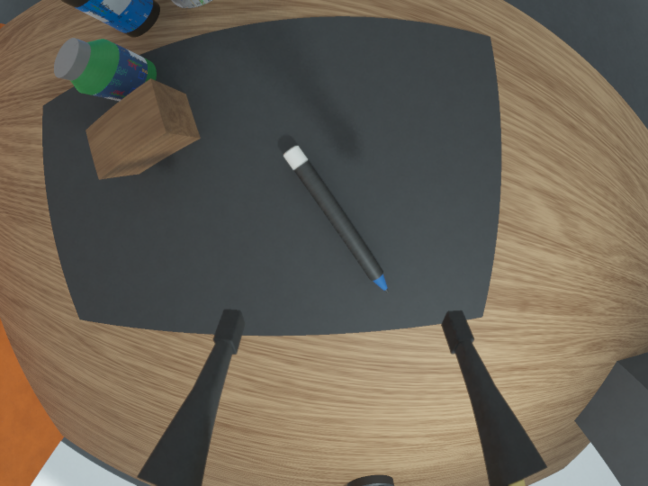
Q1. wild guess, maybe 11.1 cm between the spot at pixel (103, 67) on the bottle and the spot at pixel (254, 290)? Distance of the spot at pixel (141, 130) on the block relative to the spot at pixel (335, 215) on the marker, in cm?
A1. 15.8 centimetres

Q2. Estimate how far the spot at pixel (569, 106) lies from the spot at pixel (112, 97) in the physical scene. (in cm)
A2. 45.7 centimetres

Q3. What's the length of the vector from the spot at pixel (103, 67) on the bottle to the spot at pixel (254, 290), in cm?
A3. 22.9 centimetres

